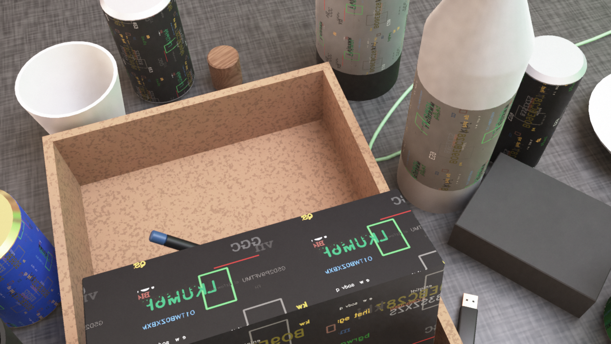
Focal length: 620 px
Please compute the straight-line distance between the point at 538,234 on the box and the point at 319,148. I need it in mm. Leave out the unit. 215
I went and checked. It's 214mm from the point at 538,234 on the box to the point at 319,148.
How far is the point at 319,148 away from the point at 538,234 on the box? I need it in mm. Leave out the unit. 214
